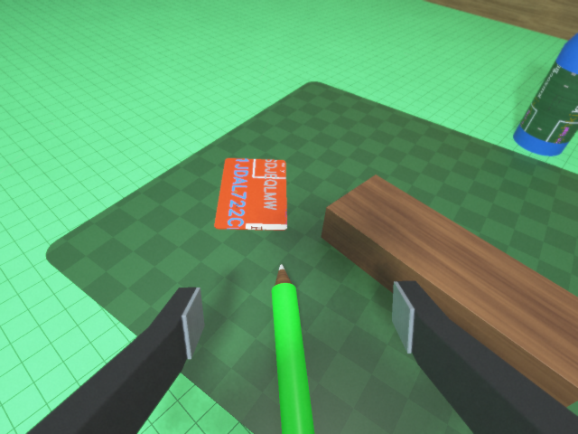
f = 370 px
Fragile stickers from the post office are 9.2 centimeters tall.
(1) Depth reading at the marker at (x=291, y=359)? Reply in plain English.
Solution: Somewhere near 18.9 centimeters.
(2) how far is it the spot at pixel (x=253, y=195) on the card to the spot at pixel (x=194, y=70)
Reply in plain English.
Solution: Roughly 24.2 centimeters.
